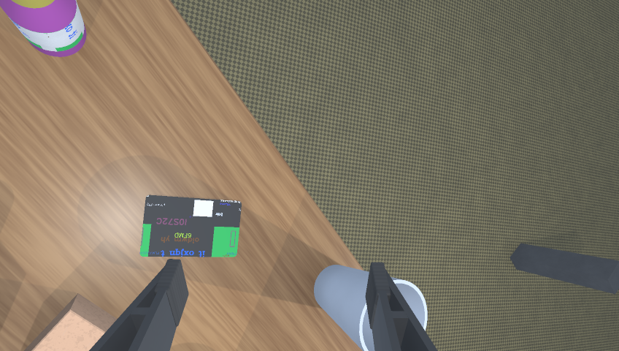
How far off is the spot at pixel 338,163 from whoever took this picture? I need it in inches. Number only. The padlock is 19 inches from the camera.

49.2

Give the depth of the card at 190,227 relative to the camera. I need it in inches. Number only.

13.4

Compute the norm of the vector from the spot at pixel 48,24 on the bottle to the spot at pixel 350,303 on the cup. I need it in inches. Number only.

11.8

